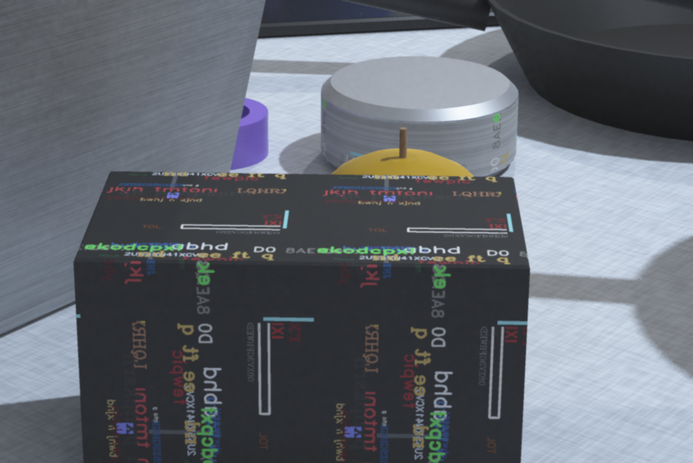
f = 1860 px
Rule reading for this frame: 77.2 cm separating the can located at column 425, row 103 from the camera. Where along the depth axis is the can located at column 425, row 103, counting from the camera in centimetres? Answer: 77.2
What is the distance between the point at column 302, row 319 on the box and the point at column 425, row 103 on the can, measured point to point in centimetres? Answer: 27.3
